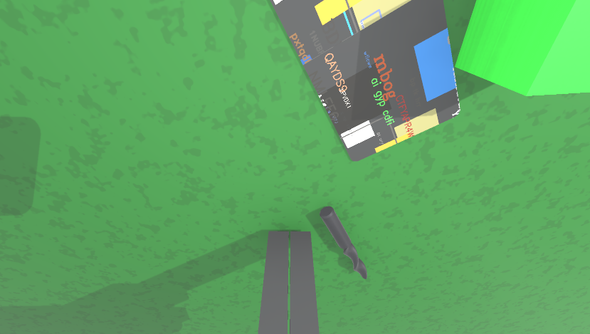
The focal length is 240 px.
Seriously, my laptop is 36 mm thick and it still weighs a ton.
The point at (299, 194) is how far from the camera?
I'd estimate 138 mm.
